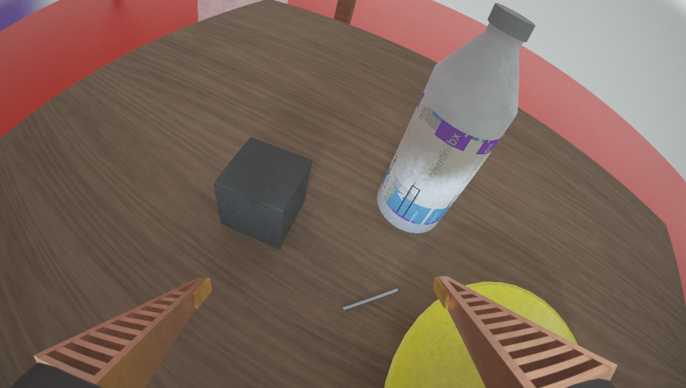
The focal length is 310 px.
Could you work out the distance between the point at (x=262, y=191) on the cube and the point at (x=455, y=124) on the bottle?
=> about 5.5in
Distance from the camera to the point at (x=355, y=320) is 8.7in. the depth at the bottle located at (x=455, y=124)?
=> about 7.5in
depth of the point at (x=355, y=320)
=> 8.7in
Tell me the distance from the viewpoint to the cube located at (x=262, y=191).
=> about 8.2in
